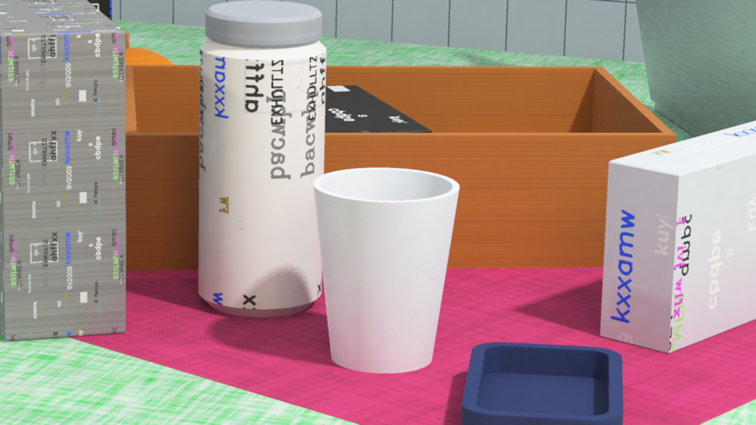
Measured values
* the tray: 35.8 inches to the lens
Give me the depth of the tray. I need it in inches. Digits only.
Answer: 35.8
